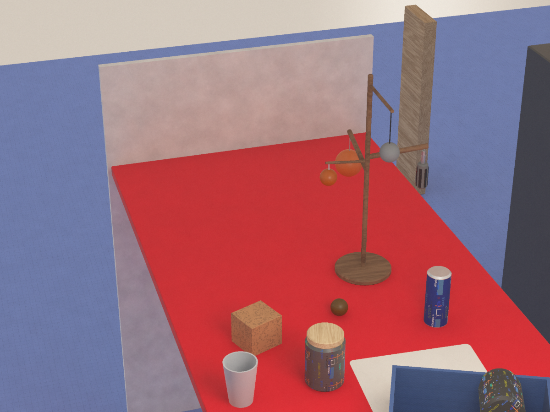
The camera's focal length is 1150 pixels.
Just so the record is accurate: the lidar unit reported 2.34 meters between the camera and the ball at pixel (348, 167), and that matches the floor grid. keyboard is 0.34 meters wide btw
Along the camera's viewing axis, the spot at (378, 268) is 2.32 meters out.
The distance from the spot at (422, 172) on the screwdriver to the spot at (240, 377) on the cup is 0.59 meters.
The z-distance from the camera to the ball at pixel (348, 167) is 2.34 meters.
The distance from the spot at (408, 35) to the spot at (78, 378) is 1.7 meters.
